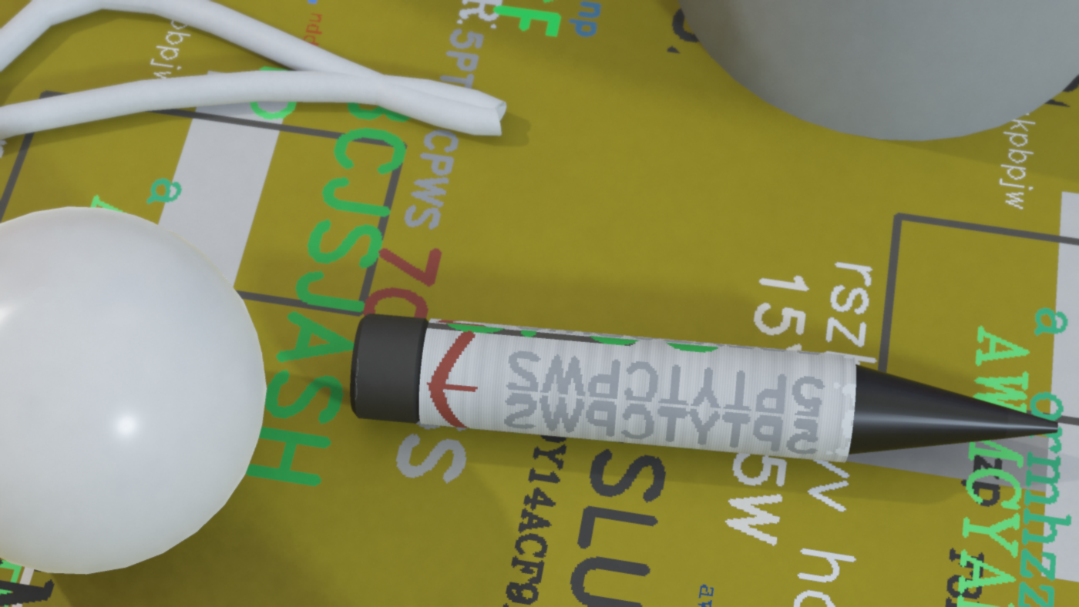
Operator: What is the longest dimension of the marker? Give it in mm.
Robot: 116
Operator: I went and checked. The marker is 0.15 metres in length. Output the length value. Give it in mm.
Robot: 150
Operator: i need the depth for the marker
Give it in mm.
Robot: 425
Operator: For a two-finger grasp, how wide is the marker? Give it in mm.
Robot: 22
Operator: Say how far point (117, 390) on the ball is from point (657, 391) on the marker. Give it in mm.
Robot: 114
